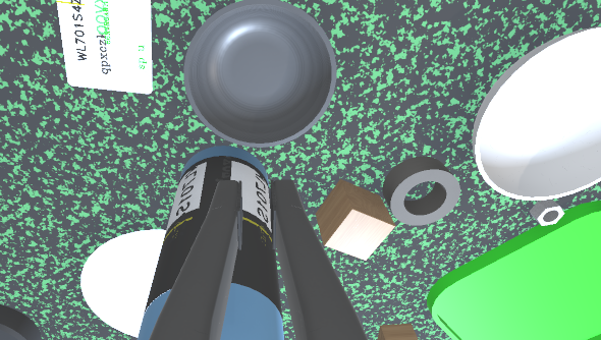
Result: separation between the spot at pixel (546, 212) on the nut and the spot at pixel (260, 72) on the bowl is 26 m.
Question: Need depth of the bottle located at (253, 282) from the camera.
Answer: Estimated at 17 cm.

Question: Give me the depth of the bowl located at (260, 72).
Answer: Depth: 24 cm.

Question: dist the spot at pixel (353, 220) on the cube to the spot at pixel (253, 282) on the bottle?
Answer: My estimate is 12 cm.

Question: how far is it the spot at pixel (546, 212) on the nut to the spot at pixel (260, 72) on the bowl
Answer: Roughly 26 cm. The 26 m figure must have the wrong number or unit.

